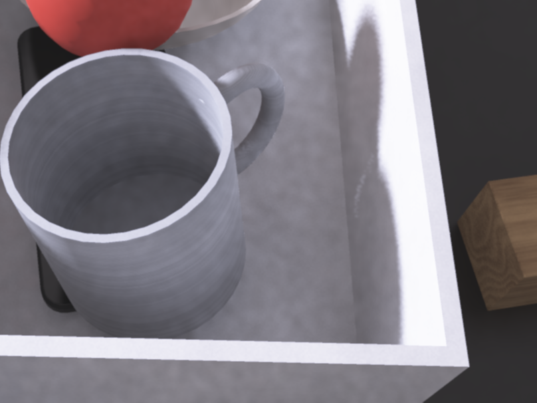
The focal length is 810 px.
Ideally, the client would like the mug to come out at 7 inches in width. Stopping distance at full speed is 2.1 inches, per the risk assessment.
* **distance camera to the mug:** 15 inches
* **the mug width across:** 4 inches
